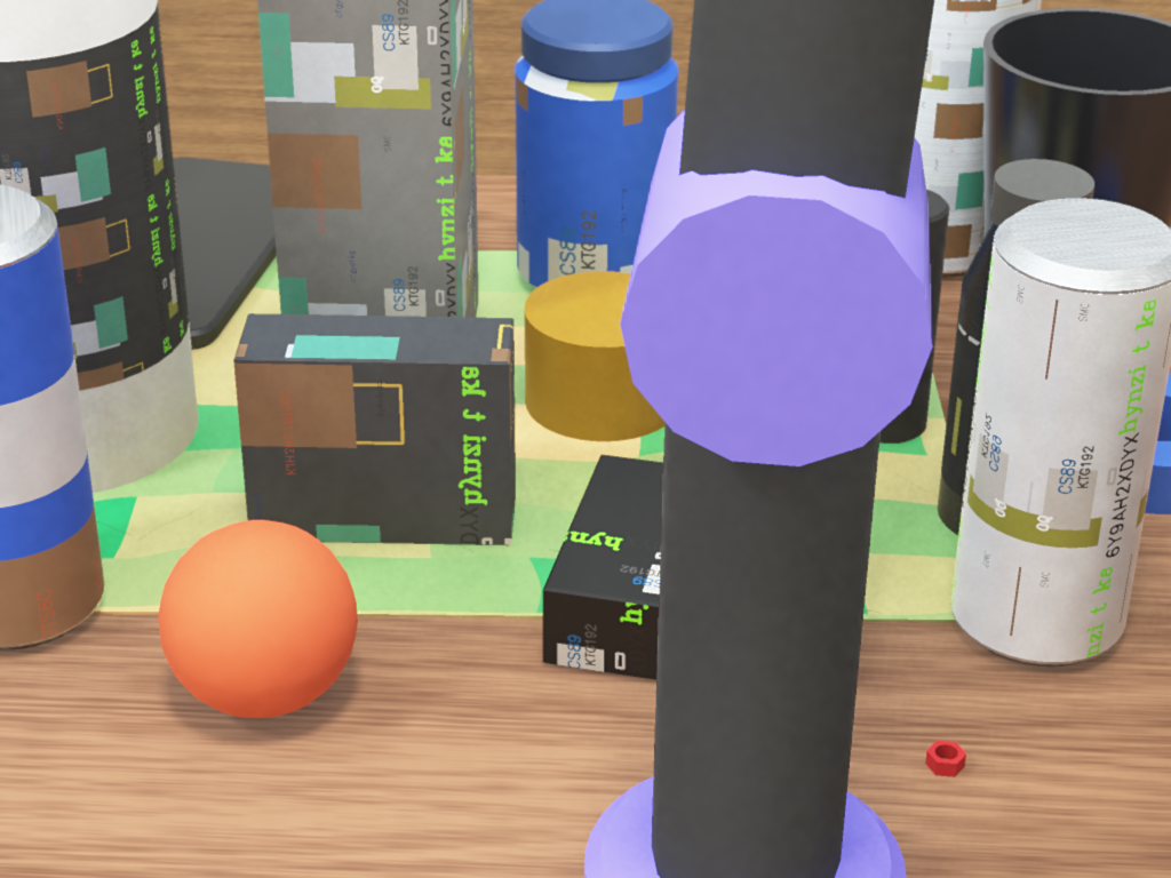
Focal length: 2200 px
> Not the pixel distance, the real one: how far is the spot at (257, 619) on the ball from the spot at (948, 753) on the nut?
7.8in
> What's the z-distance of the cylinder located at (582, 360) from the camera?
29.6in
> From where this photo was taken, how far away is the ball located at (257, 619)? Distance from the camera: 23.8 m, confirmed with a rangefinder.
I think there's been a mix-up: it looks like 23.8in, not 23.8 m.
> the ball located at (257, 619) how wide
2.2in
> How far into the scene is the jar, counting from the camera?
31.8in
